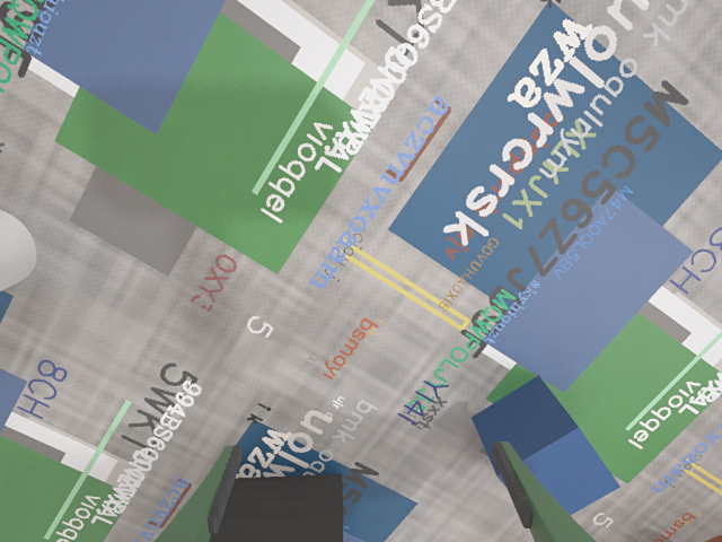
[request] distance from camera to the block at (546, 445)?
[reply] approx. 14.6 cm
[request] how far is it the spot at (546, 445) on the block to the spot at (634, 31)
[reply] approx. 13 cm
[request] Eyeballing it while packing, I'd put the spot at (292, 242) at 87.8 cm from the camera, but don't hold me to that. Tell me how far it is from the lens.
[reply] approx. 15.2 cm
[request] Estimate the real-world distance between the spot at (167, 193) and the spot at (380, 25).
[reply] approx. 8.3 cm
